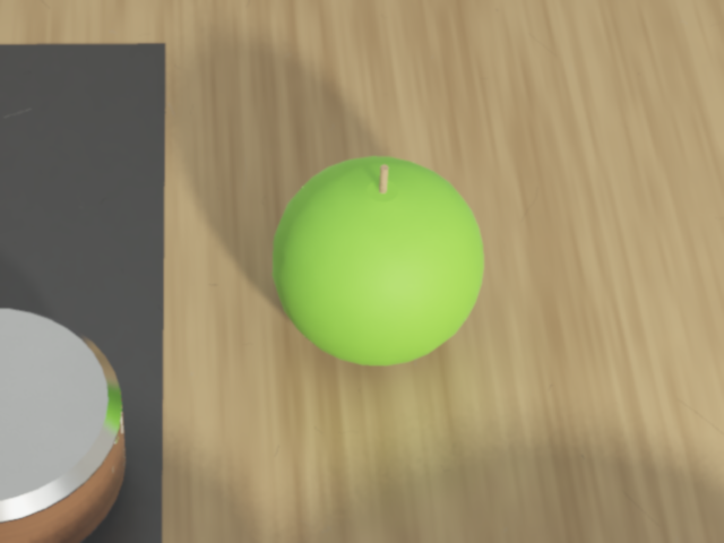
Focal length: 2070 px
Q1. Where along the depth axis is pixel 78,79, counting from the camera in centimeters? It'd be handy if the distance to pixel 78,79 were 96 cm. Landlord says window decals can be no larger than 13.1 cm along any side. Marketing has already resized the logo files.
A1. 77.7 cm.

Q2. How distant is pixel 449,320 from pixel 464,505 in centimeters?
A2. 5.9 cm.

